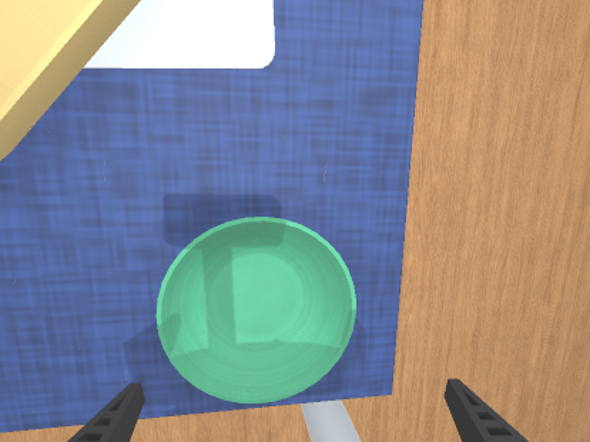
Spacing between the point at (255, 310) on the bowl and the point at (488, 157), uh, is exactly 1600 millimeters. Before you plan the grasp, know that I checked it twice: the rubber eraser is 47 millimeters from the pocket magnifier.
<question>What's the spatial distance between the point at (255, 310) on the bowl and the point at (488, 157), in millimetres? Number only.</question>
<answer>1600</answer>
